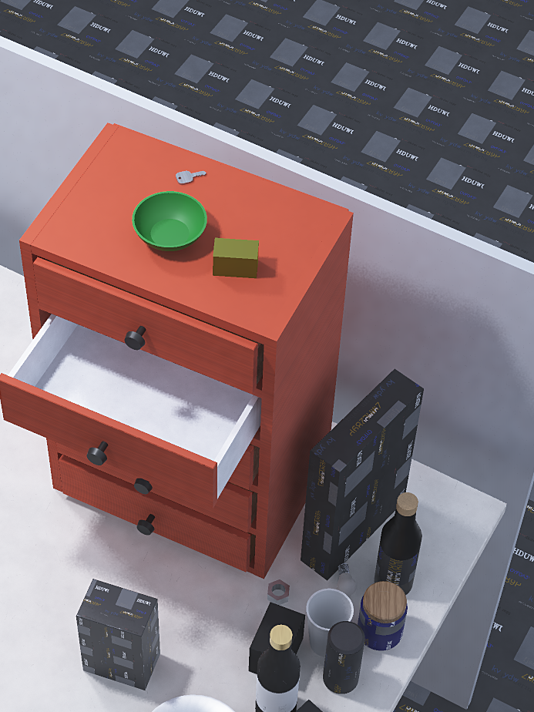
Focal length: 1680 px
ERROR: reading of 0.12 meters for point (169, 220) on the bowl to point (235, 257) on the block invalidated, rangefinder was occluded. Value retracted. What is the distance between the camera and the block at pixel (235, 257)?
2.13 meters
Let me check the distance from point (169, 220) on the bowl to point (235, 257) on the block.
0.13 meters
